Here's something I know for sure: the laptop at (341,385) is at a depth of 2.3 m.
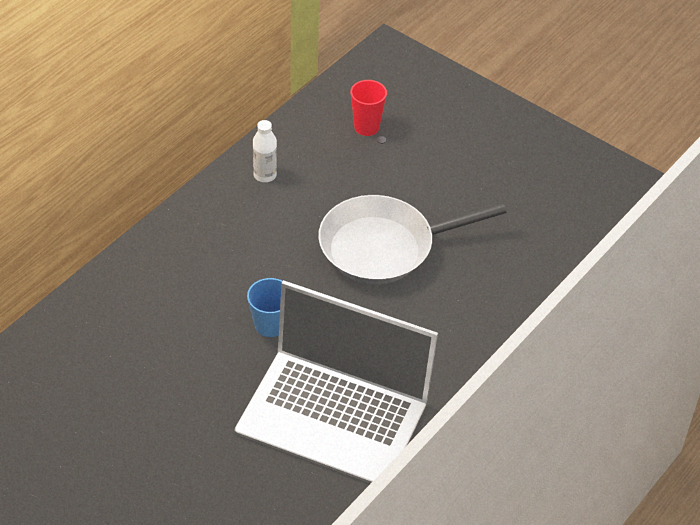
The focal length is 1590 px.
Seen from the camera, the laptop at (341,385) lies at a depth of 2.3 m.
